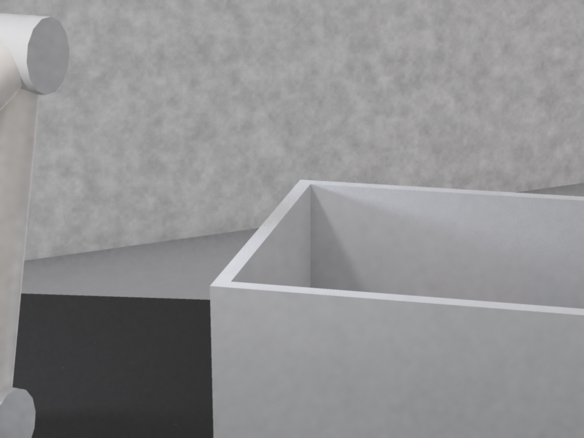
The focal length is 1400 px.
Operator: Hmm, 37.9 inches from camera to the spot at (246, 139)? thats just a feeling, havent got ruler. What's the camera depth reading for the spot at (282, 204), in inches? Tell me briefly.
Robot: The depth is 49.4 inches.
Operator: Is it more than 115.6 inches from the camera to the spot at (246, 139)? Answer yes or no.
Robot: Yes
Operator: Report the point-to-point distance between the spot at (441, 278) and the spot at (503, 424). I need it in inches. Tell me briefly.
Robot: Straight line: 11.8 inches.
